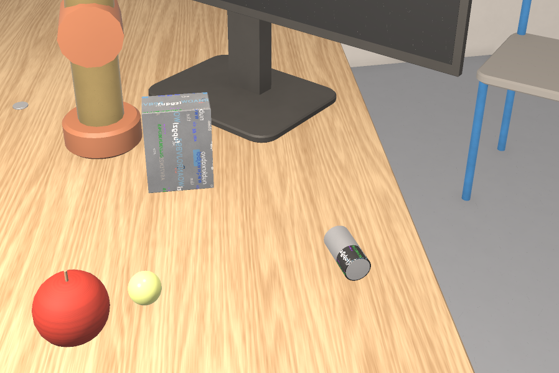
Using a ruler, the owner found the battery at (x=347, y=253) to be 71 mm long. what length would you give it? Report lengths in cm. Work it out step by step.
Physical size ~ 7.1 cm (your figure)
There's nothing to calculate: the length is 7.1 cm.
